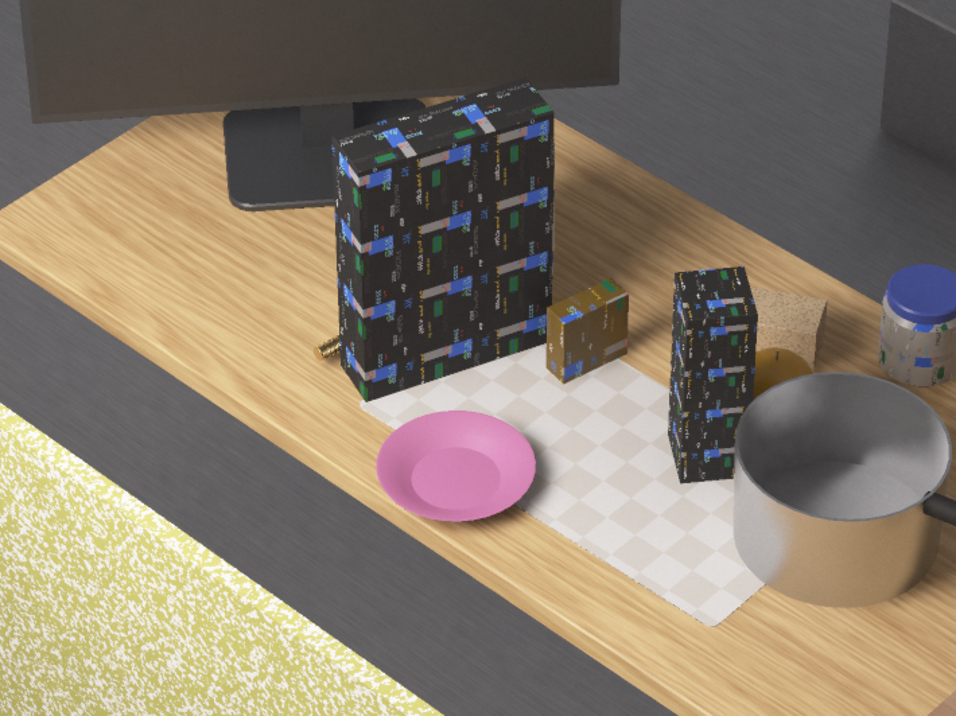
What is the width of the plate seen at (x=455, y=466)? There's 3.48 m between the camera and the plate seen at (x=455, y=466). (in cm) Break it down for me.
Depth ≈ 348.0 cm (from the question)
Opposite edges: (376, 465), (535, 465)
Apparent size = 535 − 376 = 159 px
Focal length ≈ 3640 px
True size = depth × apparent size / focal length = 348.0 × 159 / 3640 = 15.2 cm
